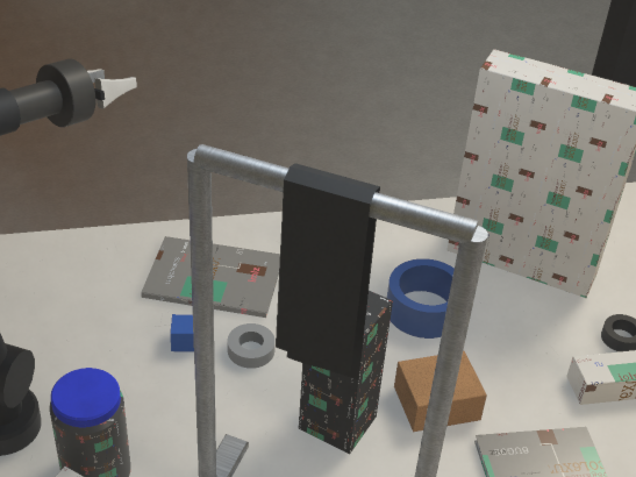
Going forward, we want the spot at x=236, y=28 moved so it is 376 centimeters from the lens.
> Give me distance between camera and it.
317 centimeters, roughly.
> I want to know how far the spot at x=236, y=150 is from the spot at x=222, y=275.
About 130 centimeters apart.
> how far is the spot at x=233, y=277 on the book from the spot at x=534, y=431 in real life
~45 centimeters
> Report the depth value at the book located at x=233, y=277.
It's roughly 144 centimeters from the lens.
